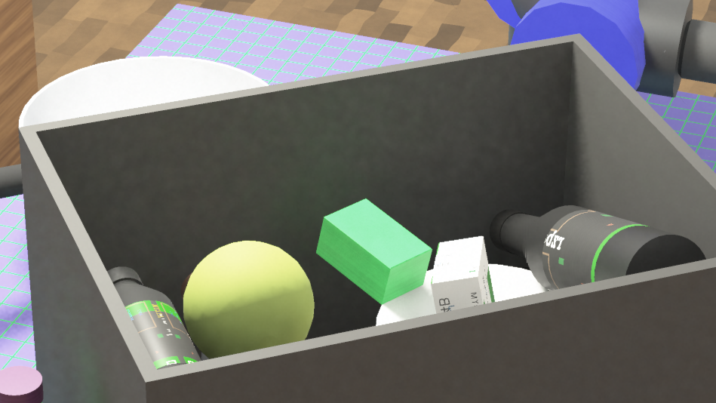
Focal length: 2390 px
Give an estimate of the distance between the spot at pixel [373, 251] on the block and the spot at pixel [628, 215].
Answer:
0.18 m
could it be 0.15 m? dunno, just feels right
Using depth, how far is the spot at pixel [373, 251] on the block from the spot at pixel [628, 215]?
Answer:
0.18 m
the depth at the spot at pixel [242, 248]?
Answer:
1.45 m
